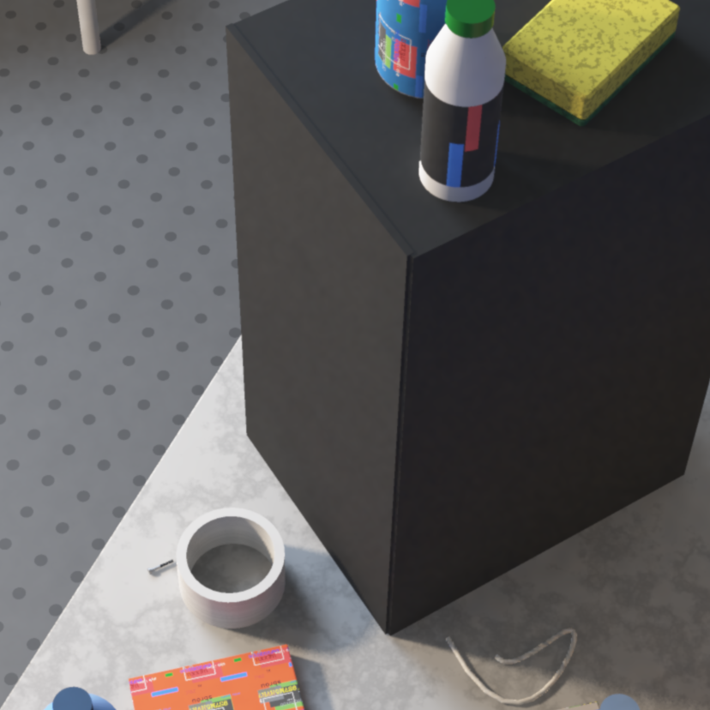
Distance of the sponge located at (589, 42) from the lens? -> 1.45 m.
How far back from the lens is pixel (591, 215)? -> 1.47 m.
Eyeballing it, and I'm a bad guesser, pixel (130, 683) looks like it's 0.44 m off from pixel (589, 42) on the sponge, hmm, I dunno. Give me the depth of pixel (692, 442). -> 1.87 m.
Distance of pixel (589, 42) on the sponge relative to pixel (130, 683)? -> 0.68 m.
